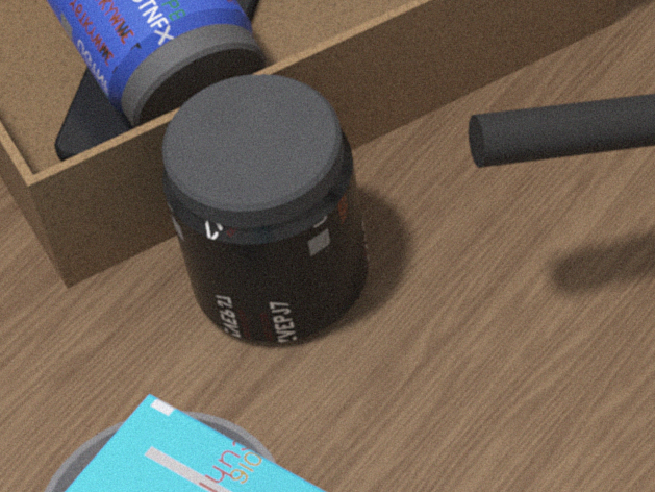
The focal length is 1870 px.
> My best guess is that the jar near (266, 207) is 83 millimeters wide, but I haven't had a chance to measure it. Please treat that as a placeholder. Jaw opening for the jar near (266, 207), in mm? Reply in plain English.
The true width of the jar near (266, 207) is 77 millimeters.
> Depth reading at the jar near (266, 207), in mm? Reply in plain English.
Seen from the camera, the jar near (266, 207) lies at a depth of 756 millimeters.
